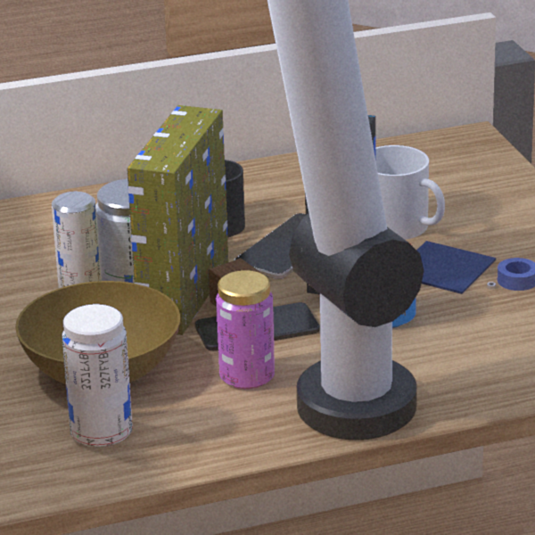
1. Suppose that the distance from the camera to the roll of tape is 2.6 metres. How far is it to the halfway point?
That would be 1.3 metres.
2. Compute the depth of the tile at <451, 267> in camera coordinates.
It's 2.6 metres away.
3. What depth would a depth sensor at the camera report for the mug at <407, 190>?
2.7 metres.
